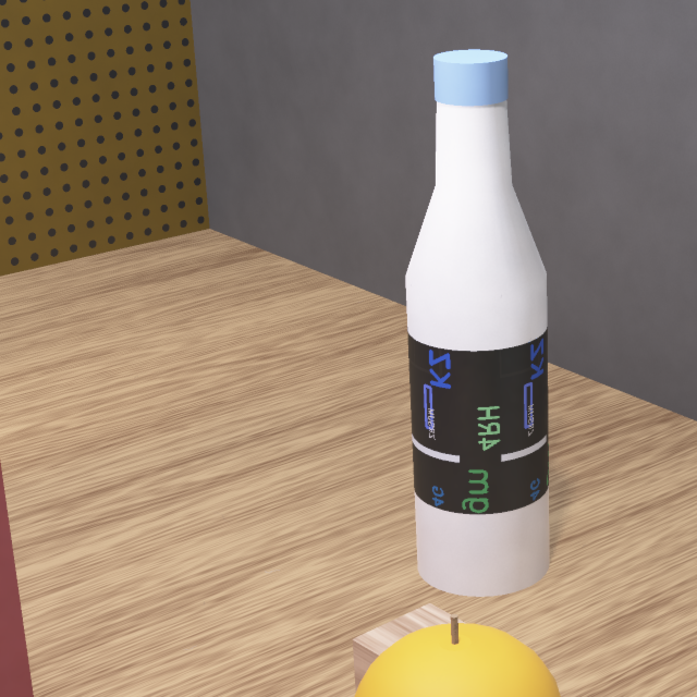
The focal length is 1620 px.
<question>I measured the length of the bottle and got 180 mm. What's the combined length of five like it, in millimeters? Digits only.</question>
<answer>900</answer>
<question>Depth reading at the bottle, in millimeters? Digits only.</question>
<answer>514</answer>
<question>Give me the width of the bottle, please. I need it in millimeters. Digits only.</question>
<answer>45</answer>
